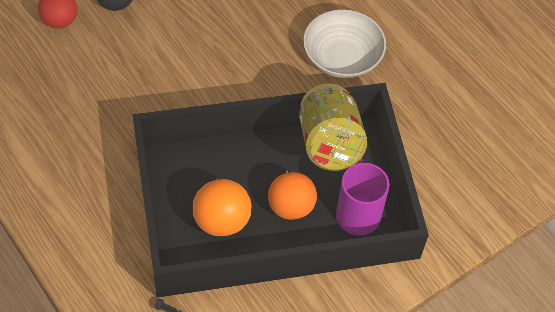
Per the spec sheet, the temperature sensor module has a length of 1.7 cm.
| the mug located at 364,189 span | 11 cm. |
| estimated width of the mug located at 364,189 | 6 cm. |
